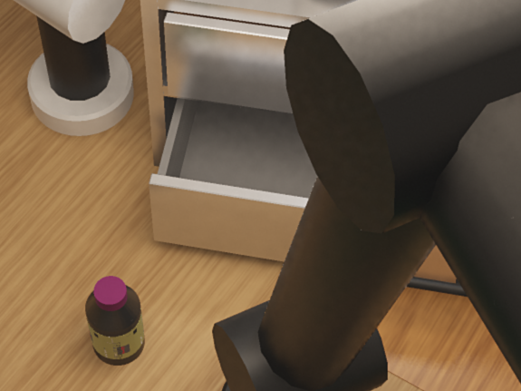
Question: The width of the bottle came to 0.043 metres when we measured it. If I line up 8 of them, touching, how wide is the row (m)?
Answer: 0.344 m

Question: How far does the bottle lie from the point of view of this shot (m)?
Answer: 0.884 m

